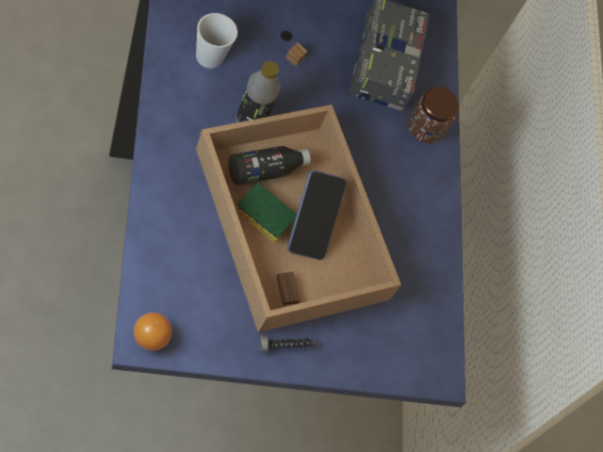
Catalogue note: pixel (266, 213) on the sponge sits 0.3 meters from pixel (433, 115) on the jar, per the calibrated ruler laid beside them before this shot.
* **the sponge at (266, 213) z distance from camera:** 1.9 meters
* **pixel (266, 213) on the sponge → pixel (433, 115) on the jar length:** 0.3 meters
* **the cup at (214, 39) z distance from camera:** 2 meters
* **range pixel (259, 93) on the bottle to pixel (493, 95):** 0.6 meters
